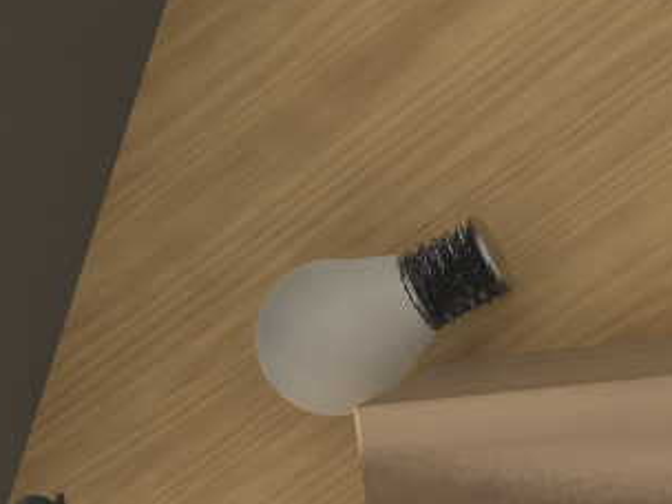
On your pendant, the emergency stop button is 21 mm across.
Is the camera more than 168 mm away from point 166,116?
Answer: yep
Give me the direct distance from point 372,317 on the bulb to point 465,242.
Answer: about 18 mm
